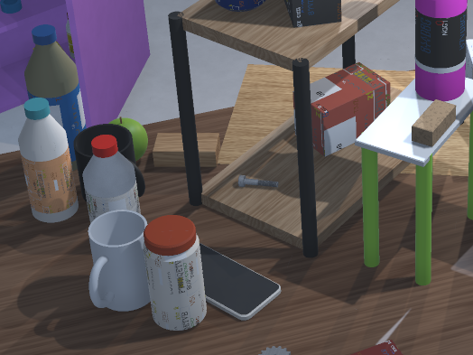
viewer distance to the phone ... 1.72 m
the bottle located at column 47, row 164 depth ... 1.79 m
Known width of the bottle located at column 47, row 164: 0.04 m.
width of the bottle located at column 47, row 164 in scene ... 0.04 m
